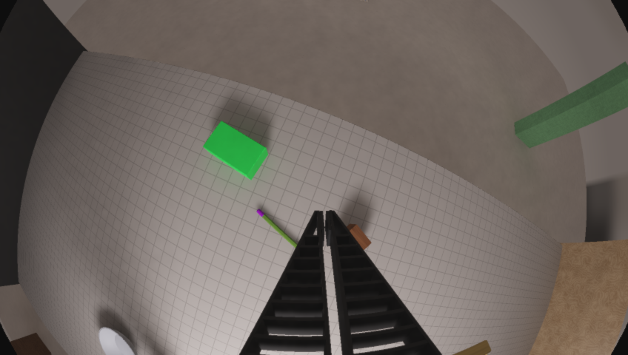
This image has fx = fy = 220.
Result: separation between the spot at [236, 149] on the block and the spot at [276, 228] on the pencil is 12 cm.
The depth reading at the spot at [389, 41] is 109.8 cm.
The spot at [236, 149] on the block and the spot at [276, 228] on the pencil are 12 cm apart.
